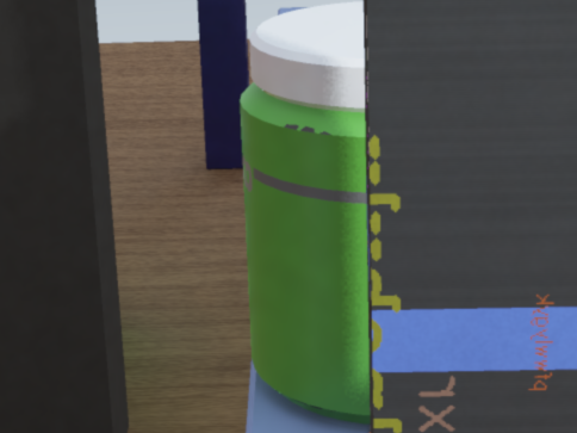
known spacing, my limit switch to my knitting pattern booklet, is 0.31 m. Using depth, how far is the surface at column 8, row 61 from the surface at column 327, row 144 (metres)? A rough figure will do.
Roughly 1.62 m.
